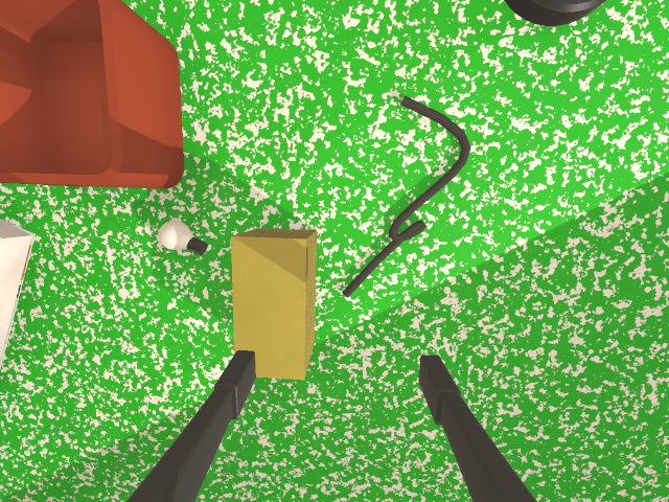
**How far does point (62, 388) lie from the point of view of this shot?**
It's 11.8 inches away.

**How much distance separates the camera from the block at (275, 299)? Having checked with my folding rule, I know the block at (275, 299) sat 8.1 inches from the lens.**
That's given as 8.1 inches.

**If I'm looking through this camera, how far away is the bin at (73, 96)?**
It's 9.6 inches away.

